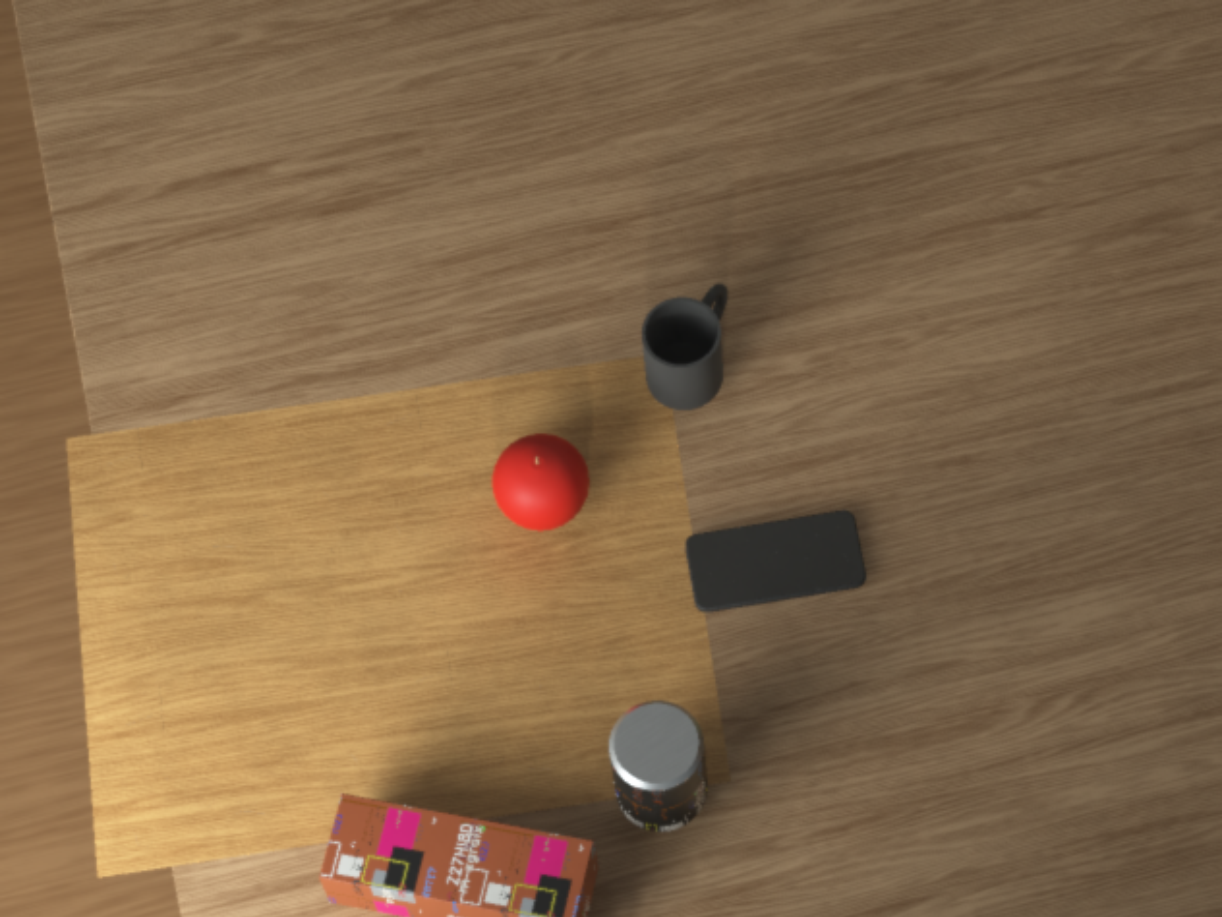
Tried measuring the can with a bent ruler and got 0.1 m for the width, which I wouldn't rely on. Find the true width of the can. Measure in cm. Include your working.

Distance from the camera ≈ 252.0 cm
Endpoints: (614, 771), (704, 760)
Span in the image = √((704 − 614)² + (771 − 760)²) = 91 px
Focal length ≈ 3260 px
Physical span = distance from the camera × span in the image ÷ focal length = 252.0 × 91 ÷ 3260 = 7.0 cm
